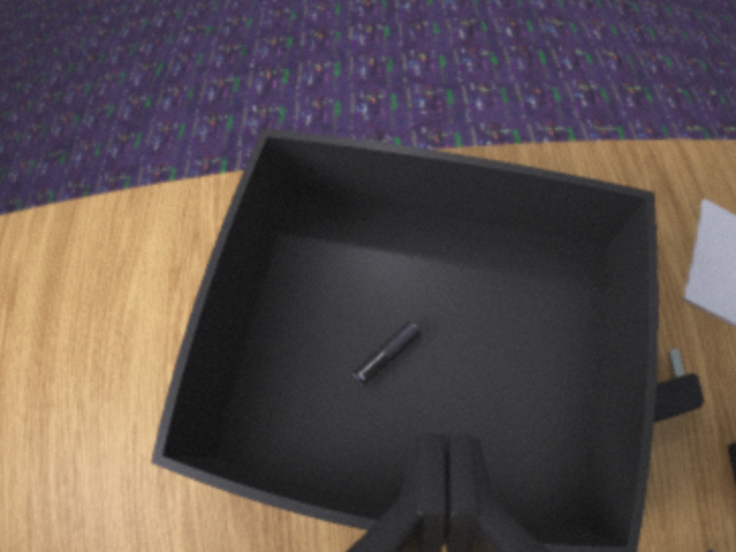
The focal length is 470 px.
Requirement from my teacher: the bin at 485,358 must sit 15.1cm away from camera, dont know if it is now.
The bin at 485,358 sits 26.2cm from the camera.
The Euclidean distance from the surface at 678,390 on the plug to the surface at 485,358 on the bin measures 11.7cm.
